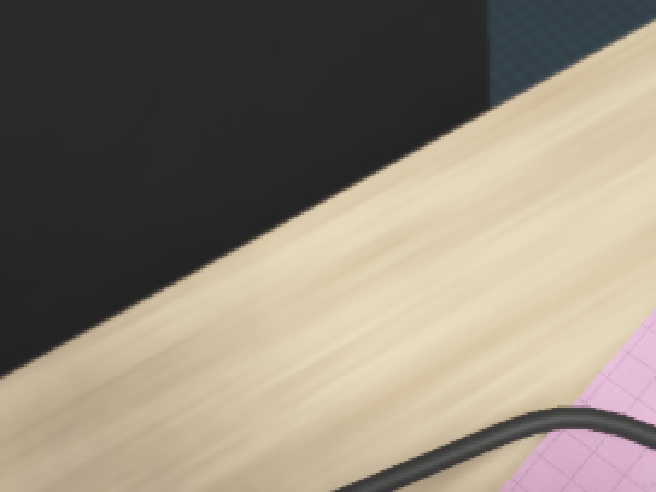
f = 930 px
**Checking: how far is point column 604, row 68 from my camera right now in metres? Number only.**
0.277

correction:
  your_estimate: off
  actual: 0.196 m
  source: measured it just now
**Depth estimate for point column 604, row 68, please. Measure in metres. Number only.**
0.196

